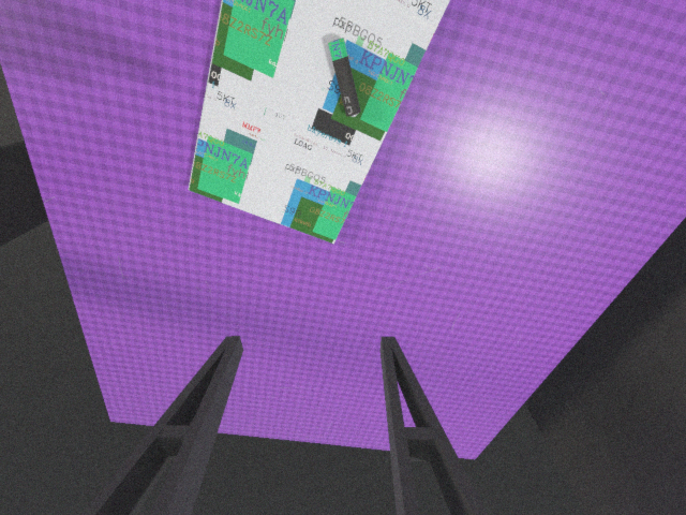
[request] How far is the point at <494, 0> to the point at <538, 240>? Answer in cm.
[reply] 19.3 centimetres.
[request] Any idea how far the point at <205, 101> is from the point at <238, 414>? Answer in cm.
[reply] 39 centimetres.
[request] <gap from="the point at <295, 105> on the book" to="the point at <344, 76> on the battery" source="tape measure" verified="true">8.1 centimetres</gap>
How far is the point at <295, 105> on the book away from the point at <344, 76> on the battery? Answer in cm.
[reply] 8.1 centimetres.
